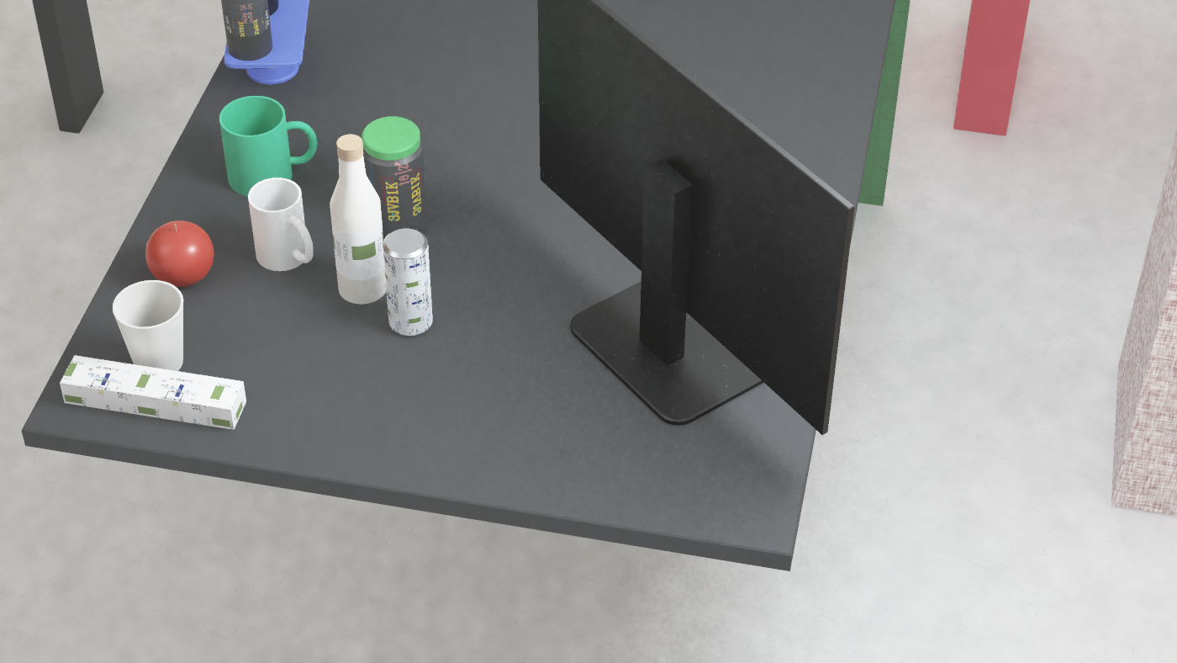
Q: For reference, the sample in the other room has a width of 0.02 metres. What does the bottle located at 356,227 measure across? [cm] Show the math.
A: Depth: about 260.4 cm
Opposite edges: (331, 221), (381, 217)
Size in the image = sqrt((381 - 331)^2 + (221 - 217)^2) = 50 px
Focal length: about 2190 px
Physical size = depth * size in the image / focal length = 260.4 * 50 / 2190 = 5.9 cm
